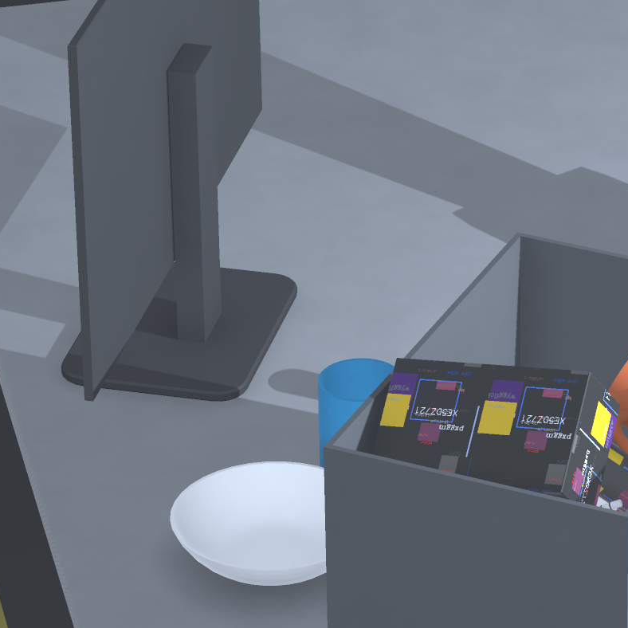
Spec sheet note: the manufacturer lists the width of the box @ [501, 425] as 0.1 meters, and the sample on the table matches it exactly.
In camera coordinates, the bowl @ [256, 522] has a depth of 4.6 meters.
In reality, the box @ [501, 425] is 0.1 meters wide.
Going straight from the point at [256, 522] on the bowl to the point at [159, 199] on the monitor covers 0.34 meters.
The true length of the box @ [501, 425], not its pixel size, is 0.19 meters.
